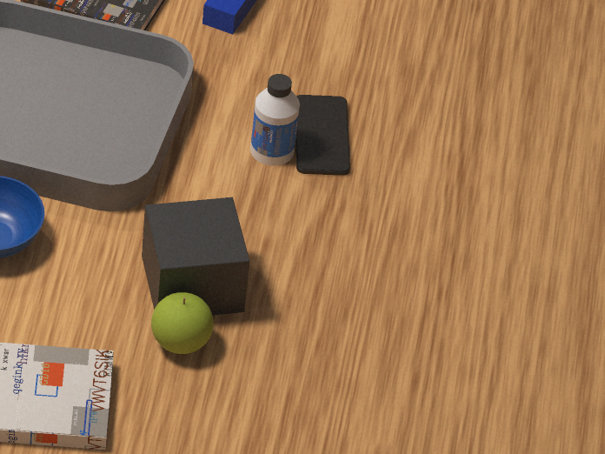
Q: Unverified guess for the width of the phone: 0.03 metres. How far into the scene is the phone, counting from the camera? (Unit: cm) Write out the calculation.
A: Real size ≈ 6.6 cm
Opposite edges: (296, 135), (348, 135)
Size in pixels = 348 - 296 = 52 px
Focal length ≈ 2780 px
Depth = focal length × real size / size in pixels = 2780 × 6.6 / 52 = 352.8 cm
